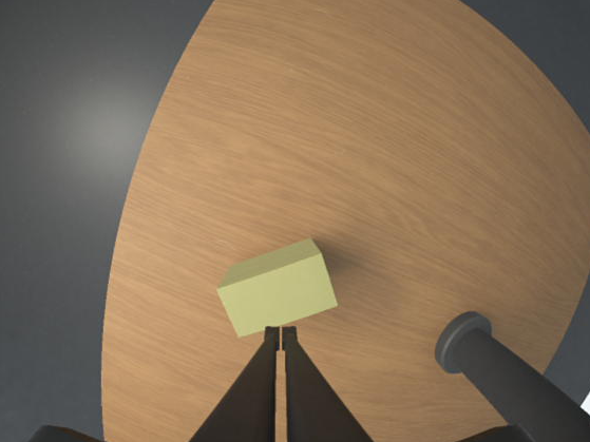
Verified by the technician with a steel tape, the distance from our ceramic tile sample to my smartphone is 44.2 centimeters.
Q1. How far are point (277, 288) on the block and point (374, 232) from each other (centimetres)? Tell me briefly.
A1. Straight line: 12.4 centimeters.

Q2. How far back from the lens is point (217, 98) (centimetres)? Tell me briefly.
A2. About 24 centimeters.

